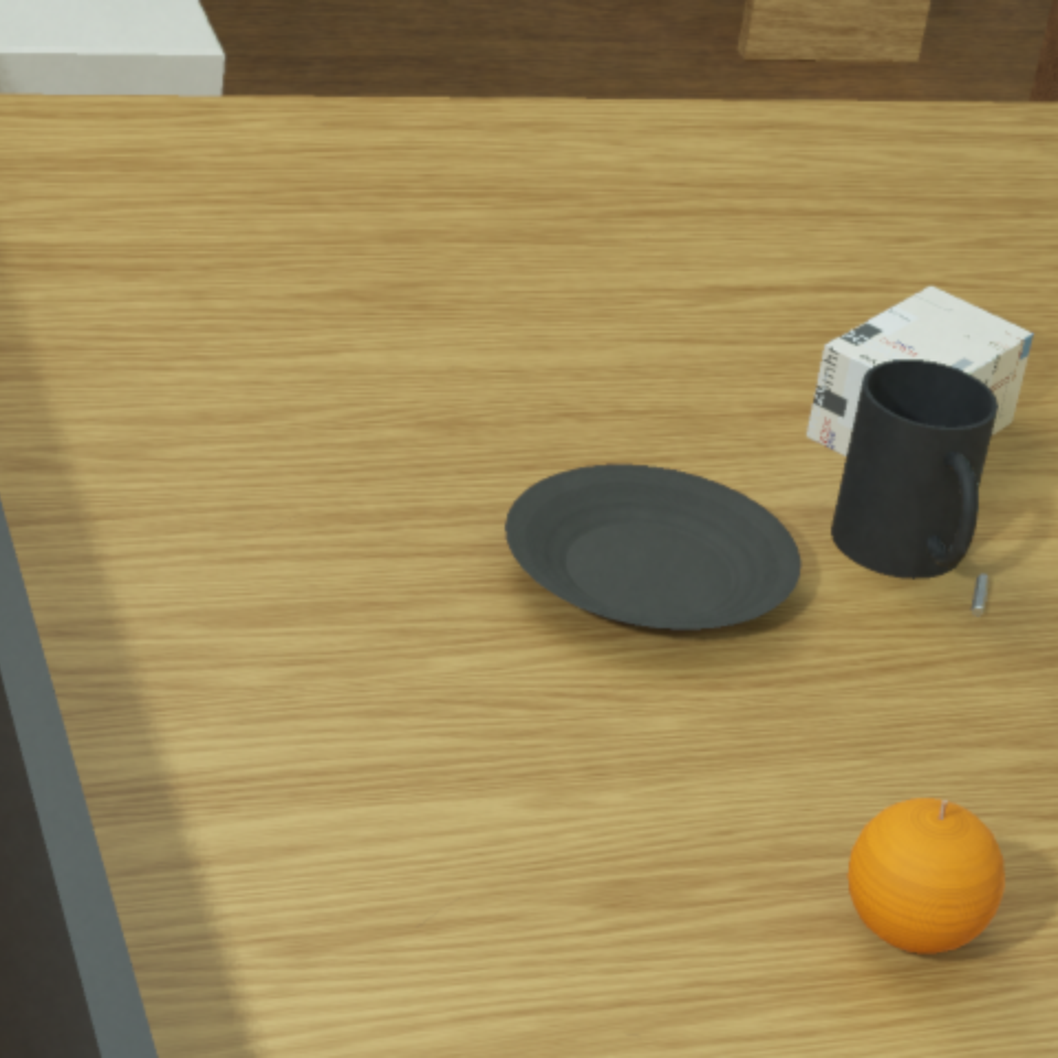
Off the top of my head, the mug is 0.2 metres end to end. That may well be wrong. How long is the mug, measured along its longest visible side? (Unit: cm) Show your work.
Distance from the camera ≈ 175.7 cm
Endpoints: (892, 576), (937, 363)
Size in the image = √((937 - 892)² + (576 - 363)²) = 218 px
Focal length ≈ 3040 px
True size = distance from the camera × size in the image / focal length = 175.7 × 218 / 3040 = 12.6 cm
